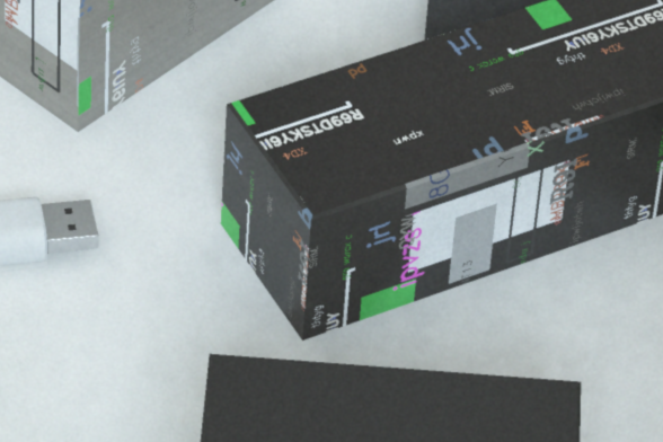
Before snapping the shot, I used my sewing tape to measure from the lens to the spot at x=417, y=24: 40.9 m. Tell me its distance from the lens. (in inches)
Roughly 40.9 inches. The 40.9 m figure must have the wrong number or unit.
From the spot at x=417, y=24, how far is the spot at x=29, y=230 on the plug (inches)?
approx. 4.9 inches
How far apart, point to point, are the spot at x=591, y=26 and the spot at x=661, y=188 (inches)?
approx. 1.6 inches
